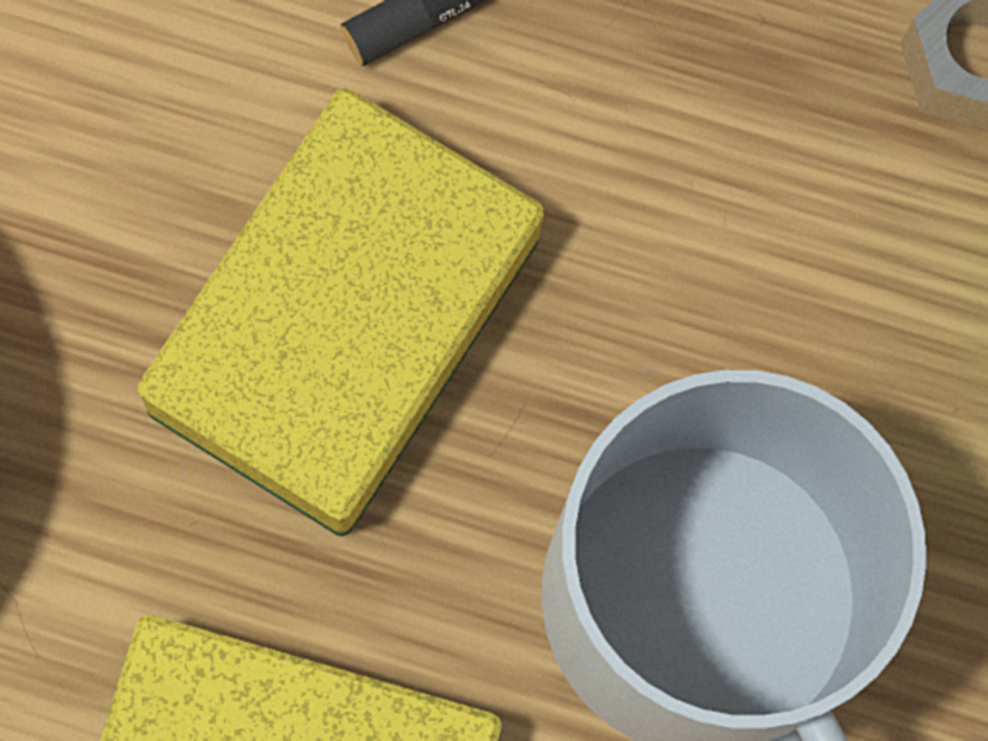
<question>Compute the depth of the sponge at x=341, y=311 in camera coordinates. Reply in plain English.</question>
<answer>I'd estimate 67.6 cm.</answer>
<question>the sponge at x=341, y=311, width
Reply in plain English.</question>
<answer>7.1 cm or so.</answer>
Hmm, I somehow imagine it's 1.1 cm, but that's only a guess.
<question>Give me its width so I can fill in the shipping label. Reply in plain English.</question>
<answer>It's about 7.1 cm across.</answer>
